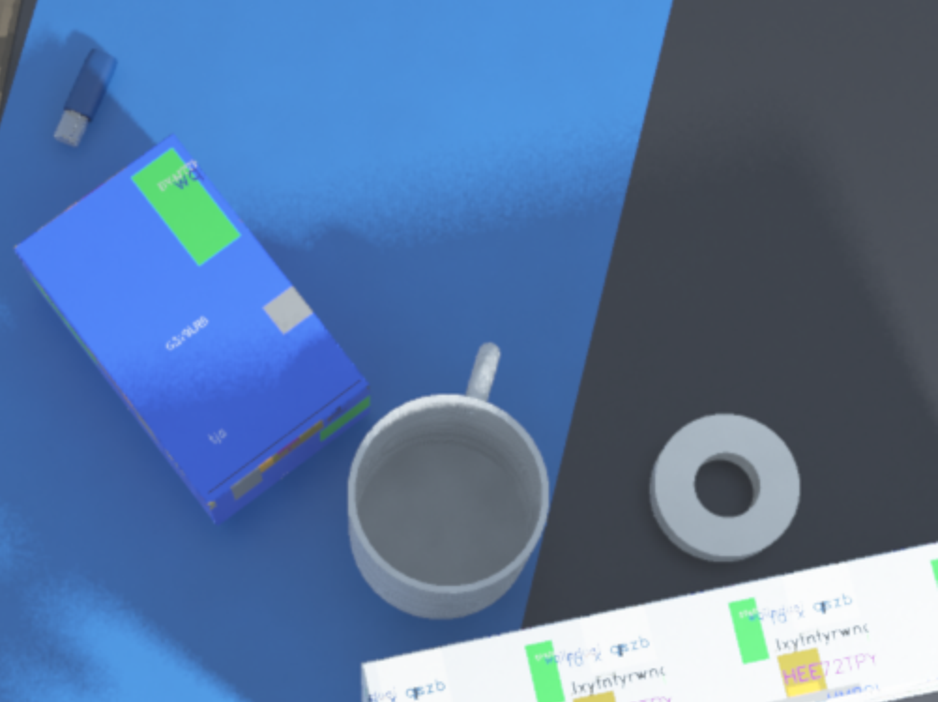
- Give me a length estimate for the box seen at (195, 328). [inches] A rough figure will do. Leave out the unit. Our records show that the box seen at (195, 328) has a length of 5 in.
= 5
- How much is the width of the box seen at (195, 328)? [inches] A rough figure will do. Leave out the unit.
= 3
